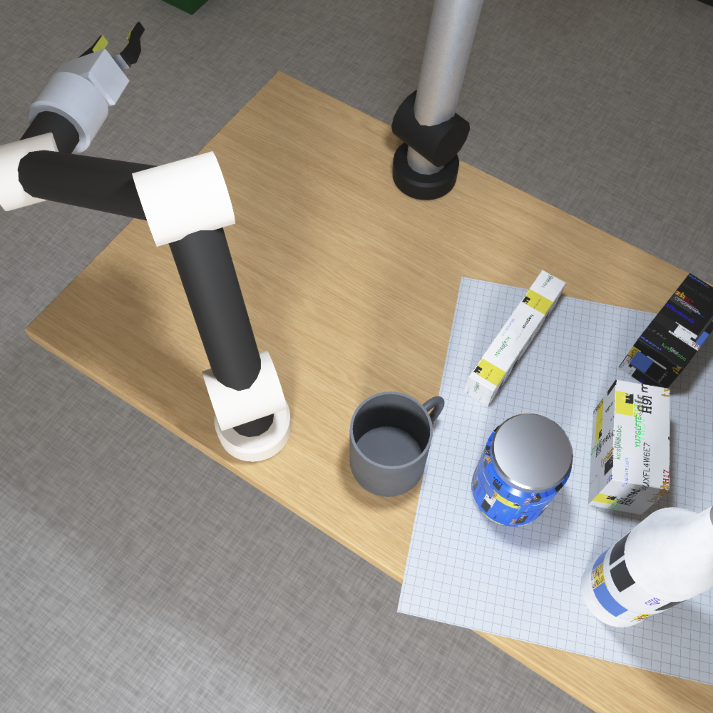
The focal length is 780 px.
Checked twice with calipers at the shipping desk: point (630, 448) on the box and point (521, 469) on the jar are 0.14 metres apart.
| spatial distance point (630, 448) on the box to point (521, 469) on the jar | 0.14 metres |
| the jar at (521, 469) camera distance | 0.785 metres |
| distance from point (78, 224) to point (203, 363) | 1.097 metres |
